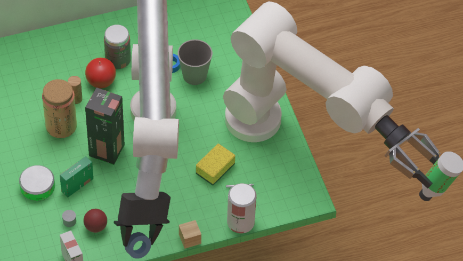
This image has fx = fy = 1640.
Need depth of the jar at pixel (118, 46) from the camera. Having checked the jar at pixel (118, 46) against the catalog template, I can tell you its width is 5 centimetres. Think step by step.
Real span ≈ 5.0 cm (your figure)
Edge pixels: (104, 47), (130, 46)
Apparent span = sqrt((130 - 104)^2 + (47 - 46)^2) = 26 px
Depth = focal length * real span / apparent span = 1640 * 5.0 / 26 = 315.4 cm
